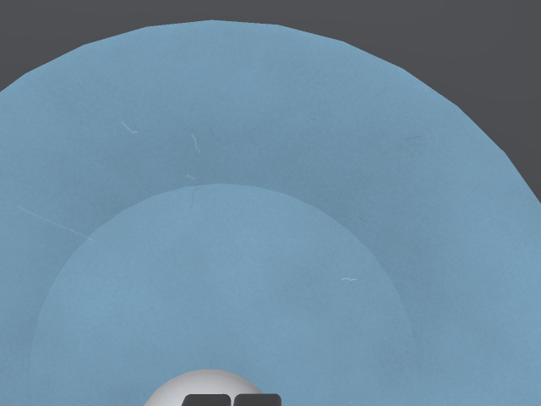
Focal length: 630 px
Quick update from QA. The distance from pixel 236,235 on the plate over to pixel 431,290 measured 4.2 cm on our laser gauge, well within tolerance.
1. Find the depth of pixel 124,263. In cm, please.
About 13.4 cm
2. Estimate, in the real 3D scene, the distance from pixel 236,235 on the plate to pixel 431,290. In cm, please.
4.2 cm
